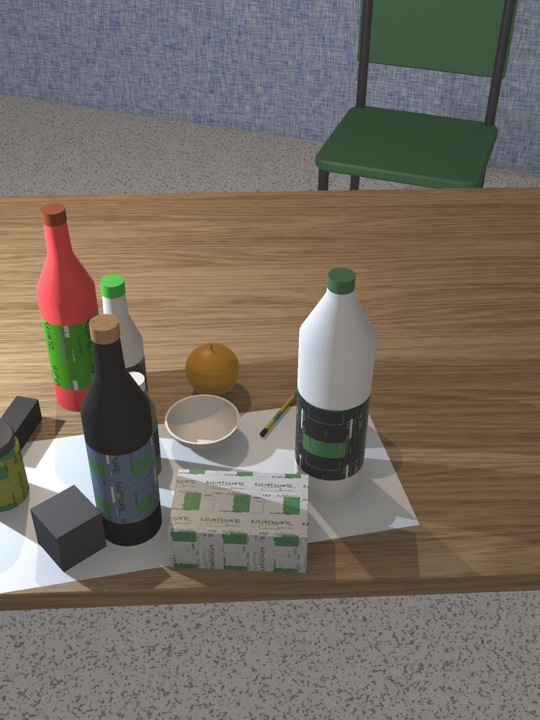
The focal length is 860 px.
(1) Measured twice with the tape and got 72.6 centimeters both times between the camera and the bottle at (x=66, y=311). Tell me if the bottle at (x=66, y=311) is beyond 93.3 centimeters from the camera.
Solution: no
